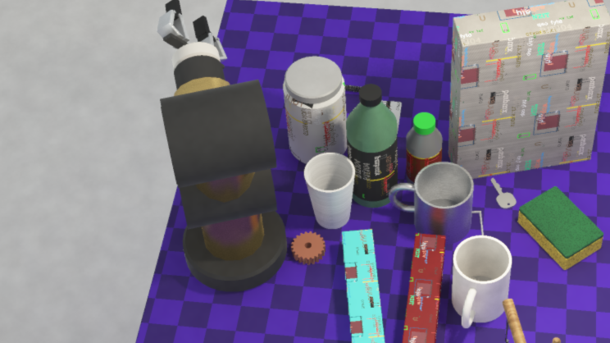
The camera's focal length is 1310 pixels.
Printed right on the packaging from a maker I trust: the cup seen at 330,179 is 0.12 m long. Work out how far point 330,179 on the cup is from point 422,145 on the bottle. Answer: Approximately 0.15 m
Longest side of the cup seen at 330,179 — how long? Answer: 0.12 m
